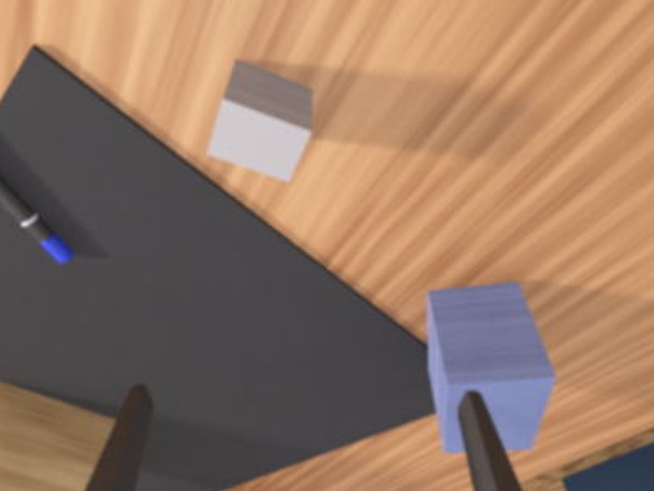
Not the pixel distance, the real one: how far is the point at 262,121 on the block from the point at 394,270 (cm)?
The distance is about 10.8 cm.
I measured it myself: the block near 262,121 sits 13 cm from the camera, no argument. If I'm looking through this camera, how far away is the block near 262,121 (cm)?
That's 13 cm.
